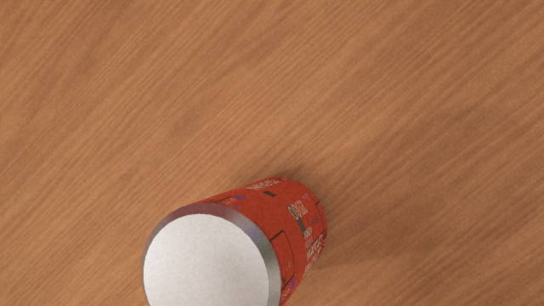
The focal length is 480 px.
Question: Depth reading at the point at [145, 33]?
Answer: Close to 34 centimeters.

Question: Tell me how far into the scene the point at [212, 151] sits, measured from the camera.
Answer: Its depth is about 33 centimeters.

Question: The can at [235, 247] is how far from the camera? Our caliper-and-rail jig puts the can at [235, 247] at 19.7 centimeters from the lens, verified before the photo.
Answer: It's 19.7 centimeters away.

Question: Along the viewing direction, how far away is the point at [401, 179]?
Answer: That's 29.5 centimeters.

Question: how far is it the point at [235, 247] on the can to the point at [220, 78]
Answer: Straight line: 15.8 centimeters.

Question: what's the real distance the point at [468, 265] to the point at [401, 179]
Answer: Straight line: 6.4 centimeters.

